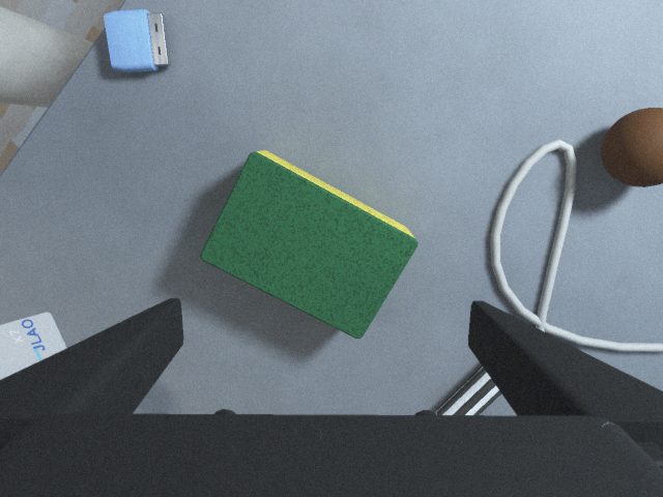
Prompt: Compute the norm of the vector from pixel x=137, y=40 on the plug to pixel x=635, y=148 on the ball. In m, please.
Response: 0.273

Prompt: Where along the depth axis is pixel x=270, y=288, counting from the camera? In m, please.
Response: 0.252

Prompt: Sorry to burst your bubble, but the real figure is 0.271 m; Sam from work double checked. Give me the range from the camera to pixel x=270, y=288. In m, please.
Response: 0.271

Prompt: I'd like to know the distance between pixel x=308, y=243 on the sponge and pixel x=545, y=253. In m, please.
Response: 0.165

